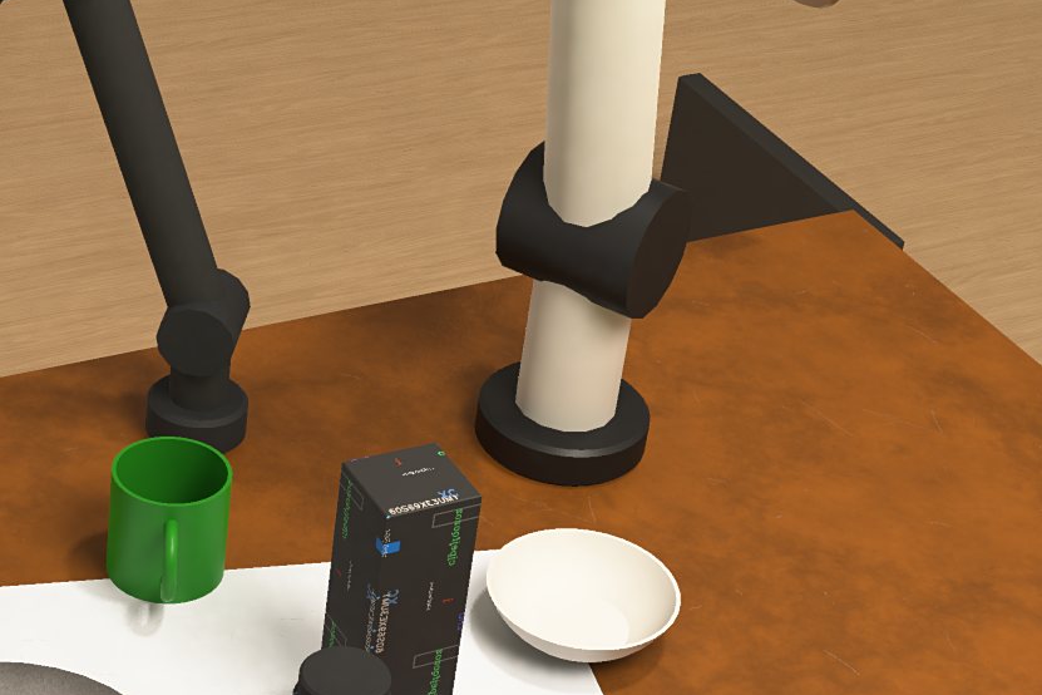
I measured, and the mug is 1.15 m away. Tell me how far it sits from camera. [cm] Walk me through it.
Distance from the camera = 115.0 cm (from the question)
Answer: 115.0 cm
